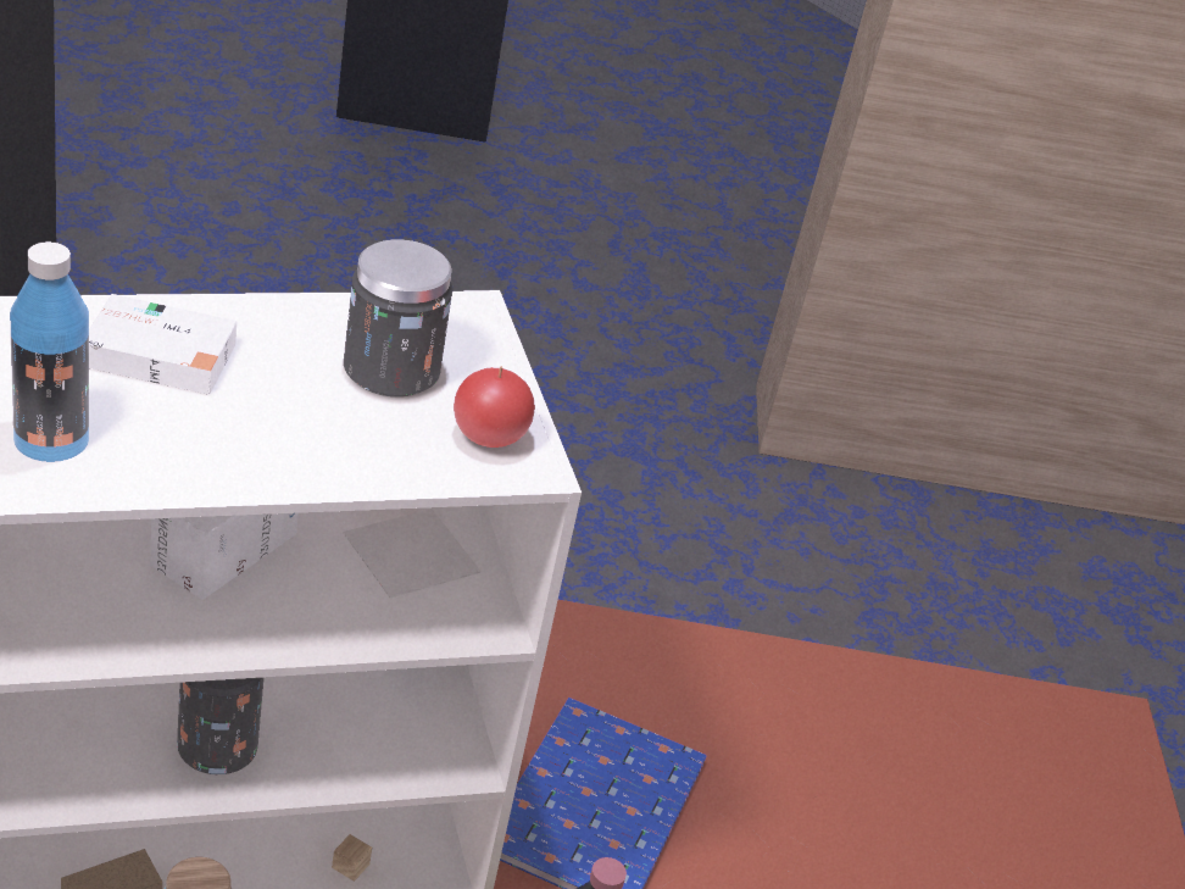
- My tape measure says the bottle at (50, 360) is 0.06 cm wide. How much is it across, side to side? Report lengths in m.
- It looks closer to 0.06m, so I'd double-check that 0.06 cm.
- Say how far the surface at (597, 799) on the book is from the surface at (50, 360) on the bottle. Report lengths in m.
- 0.85m
